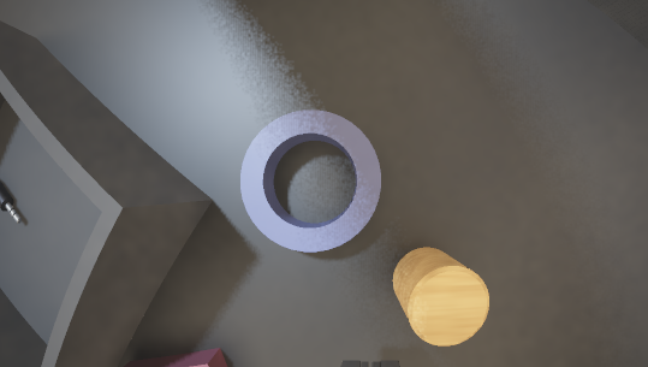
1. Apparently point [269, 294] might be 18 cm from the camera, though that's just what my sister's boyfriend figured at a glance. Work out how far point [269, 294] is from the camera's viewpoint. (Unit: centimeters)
14.3
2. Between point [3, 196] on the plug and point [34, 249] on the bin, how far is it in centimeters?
3.3
